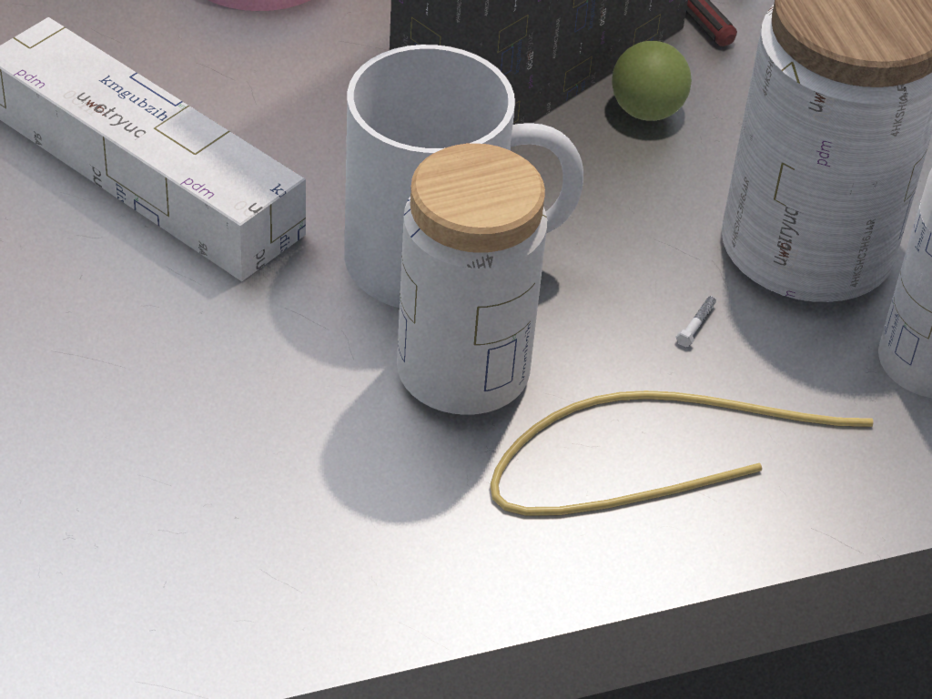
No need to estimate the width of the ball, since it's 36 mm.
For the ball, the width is 36 mm.
